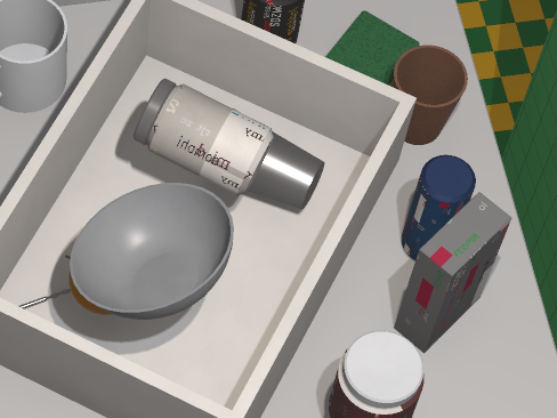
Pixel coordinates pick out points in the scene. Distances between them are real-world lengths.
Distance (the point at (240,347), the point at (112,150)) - 26 centimetres.
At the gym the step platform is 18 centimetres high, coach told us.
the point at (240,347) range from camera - 210 centimetres.
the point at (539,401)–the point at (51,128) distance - 54 centimetres.
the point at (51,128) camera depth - 207 centimetres.
